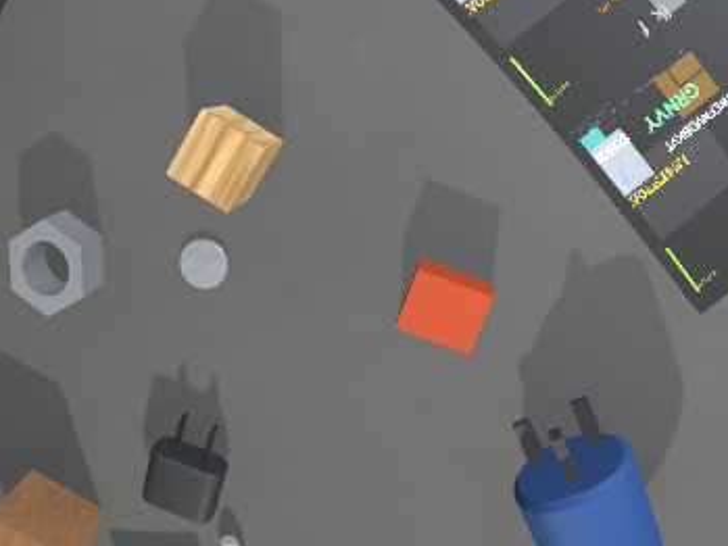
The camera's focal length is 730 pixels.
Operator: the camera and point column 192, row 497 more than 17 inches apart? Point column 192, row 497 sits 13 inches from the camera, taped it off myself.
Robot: No.
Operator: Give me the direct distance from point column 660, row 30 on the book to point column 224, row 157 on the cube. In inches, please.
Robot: 6.8 inches.
